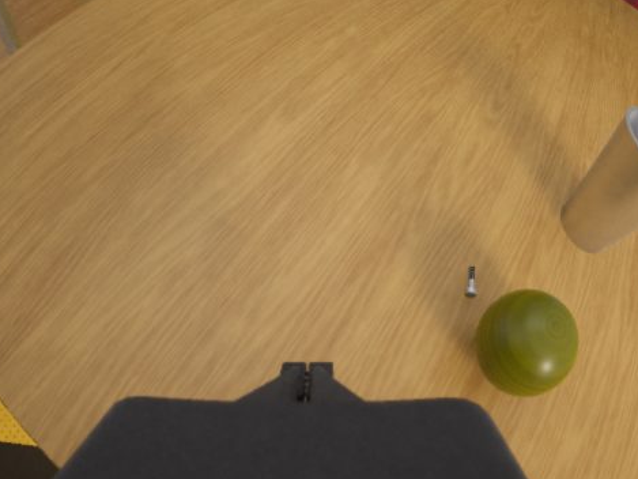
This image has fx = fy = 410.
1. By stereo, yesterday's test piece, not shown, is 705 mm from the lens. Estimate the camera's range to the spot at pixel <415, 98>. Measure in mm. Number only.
313
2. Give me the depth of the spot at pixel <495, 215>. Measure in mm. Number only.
262
